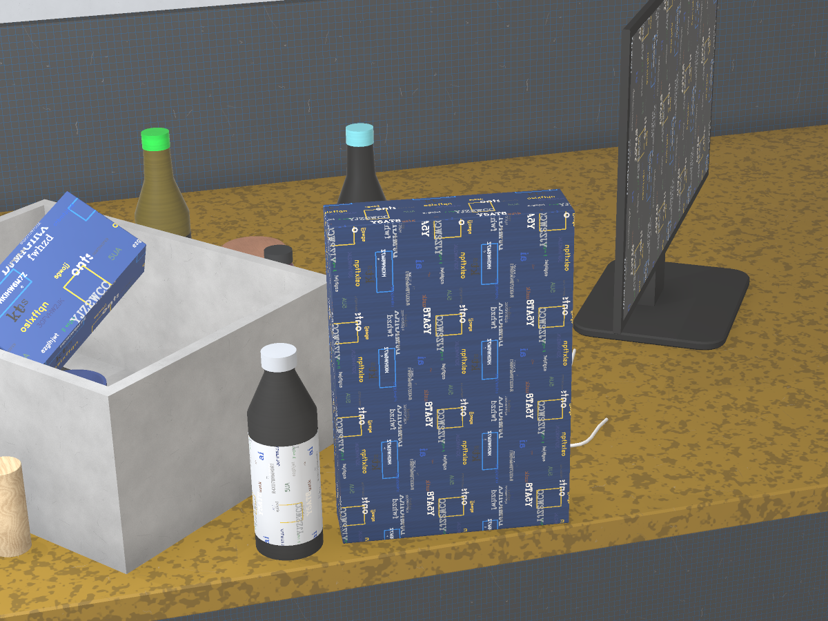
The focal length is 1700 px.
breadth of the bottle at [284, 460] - 0.06 metres
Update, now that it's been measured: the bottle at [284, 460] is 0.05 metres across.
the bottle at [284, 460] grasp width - 0.05 metres
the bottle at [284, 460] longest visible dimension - 0.17 metres
